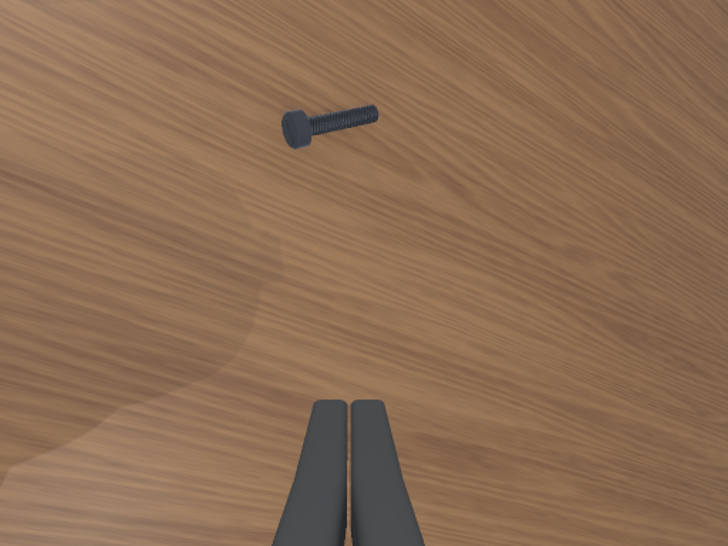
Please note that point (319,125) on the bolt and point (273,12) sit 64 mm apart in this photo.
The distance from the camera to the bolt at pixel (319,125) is 260 mm.
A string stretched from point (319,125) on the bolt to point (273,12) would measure 64 mm.
